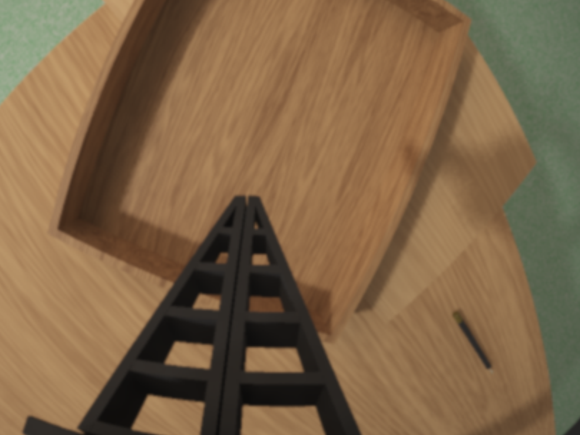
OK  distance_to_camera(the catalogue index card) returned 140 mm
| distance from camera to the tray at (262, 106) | 248 mm |
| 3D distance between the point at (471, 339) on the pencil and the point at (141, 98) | 419 mm |
